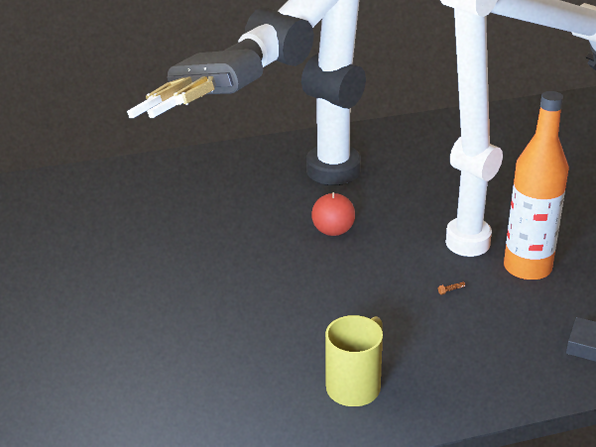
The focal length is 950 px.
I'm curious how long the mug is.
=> 0.12 m.
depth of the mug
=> 1.23 m.
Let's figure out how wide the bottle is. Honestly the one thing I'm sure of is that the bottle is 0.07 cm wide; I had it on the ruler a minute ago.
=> 0.07 cm can't be right. It looks like about 0.07 m.
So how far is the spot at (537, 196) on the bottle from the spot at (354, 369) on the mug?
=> 0.4 m.
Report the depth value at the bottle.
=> 1.4 m.
